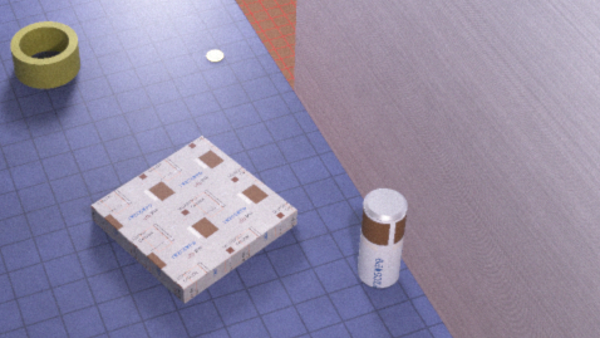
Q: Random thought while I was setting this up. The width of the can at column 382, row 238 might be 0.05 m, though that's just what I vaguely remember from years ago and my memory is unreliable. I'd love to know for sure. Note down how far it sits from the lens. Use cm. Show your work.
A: Actual size: about 5.0 cm
Edge pixels: (360, 236), (401, 239)
Size in the image = sqrt((401 - 360)^2 + (239 - 236)^2) = 41 px
Focal length: about 1240 px
Depth = focal length * actual size / size in the image = 1240 * 5.0 / 41 = 151.2 cm
